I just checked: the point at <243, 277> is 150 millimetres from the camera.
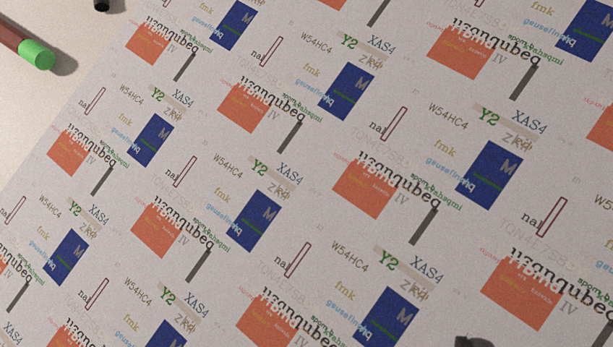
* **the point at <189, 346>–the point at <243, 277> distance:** 27 millimetres
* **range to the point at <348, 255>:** 142 millimetres
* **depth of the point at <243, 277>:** 150 millimetres
